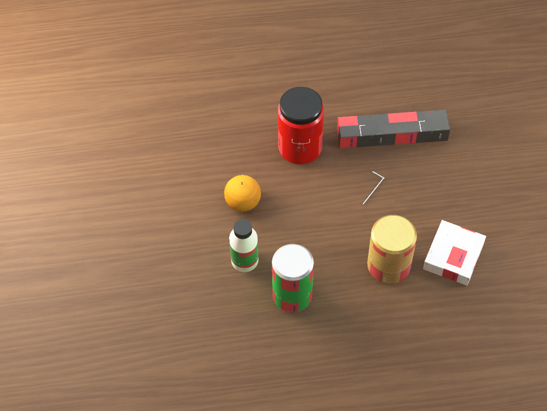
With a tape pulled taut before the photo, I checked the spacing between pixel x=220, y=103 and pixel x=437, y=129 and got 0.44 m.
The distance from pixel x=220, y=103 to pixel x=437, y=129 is 0.44 m.
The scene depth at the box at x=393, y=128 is 2.2 m.
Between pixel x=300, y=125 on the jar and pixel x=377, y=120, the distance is 0.19 m.
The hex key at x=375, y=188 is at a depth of 2.17 m.
